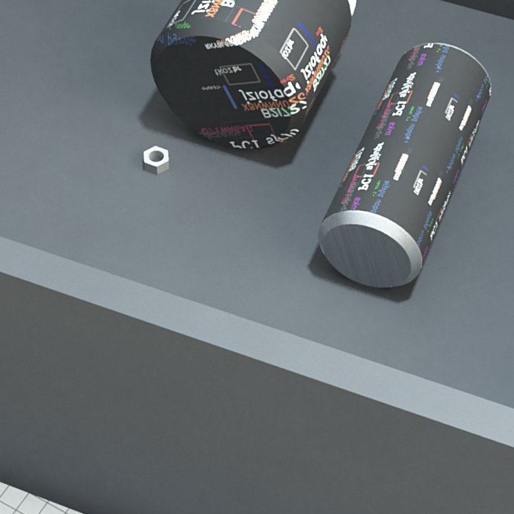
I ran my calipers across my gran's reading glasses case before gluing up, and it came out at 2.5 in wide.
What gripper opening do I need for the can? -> 2 in.
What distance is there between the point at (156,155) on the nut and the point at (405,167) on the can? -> 5.7 in.
